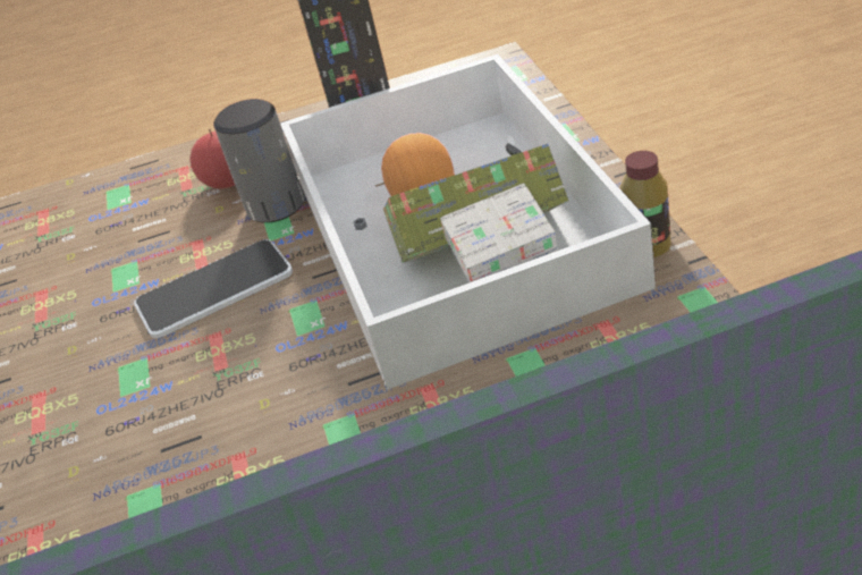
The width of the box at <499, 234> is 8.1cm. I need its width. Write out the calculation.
Real size: about 8.1 cm (given)
Answer: 8.1 cm
